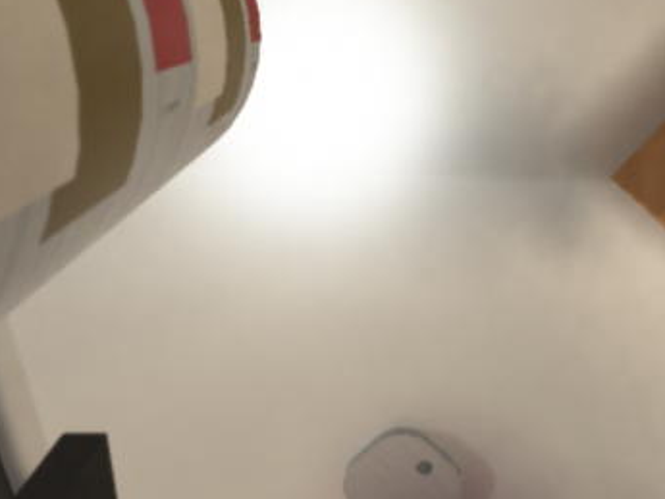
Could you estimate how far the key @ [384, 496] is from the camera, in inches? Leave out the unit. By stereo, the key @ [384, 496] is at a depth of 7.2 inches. 7.2
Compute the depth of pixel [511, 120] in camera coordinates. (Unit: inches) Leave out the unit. 6.2
